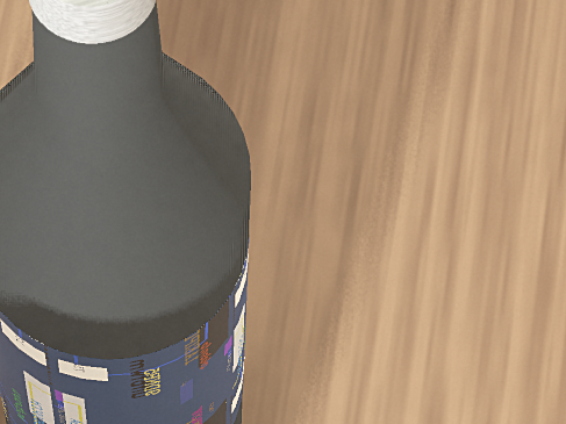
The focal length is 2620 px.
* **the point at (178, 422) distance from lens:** 761 millimeters
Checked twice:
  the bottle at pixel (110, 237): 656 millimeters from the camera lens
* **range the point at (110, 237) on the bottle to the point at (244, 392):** 215 millimeters
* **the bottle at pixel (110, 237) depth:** 656 millimeters
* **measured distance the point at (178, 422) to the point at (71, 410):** 34 millimeters
